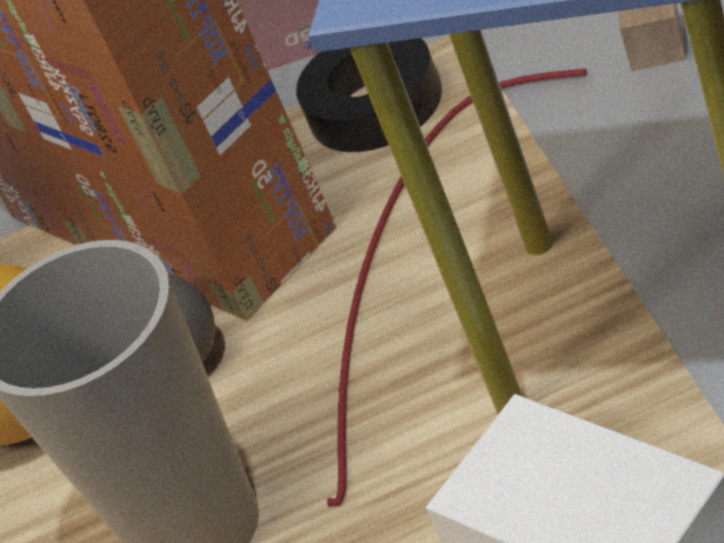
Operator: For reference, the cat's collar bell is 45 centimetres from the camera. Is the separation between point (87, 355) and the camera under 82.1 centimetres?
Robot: yes
